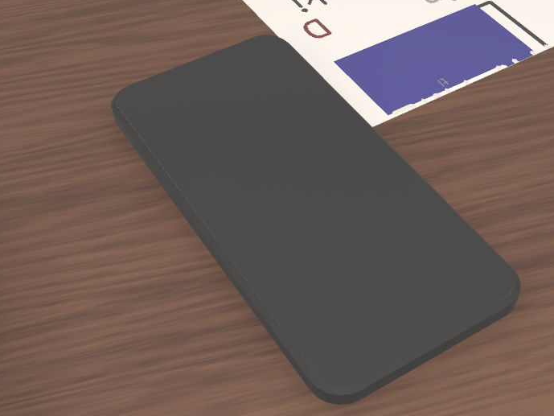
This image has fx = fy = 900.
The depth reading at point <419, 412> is 236 millimeters.
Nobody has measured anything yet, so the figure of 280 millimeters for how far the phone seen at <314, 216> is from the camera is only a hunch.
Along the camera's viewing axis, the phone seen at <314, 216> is 273 millimeters out.
